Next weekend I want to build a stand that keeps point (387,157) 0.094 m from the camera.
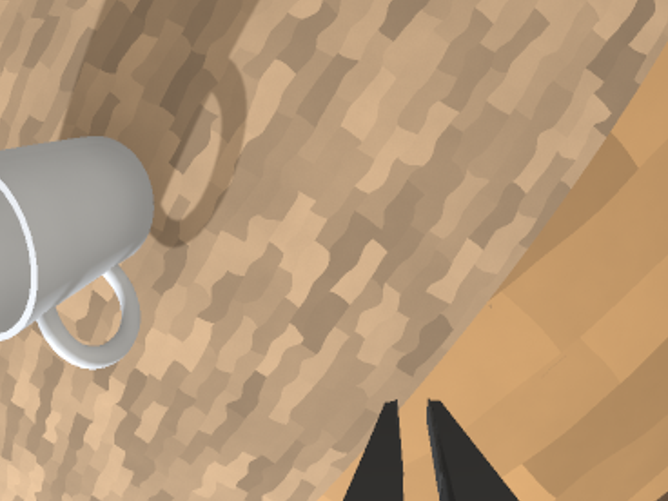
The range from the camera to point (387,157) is 0.233 m.
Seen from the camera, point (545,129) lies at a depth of 0.223 m.
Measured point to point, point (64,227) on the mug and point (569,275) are 0.241 m apart.
